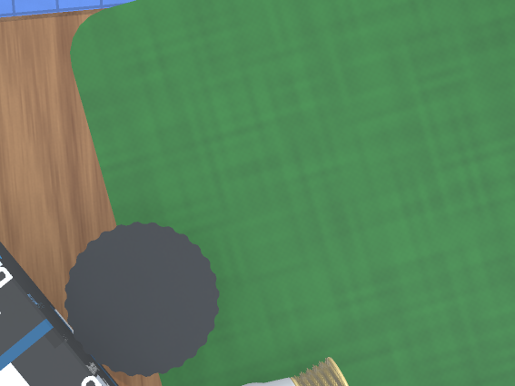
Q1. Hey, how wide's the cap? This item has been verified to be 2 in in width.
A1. 2 in

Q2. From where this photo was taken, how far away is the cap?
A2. about 13.2 in

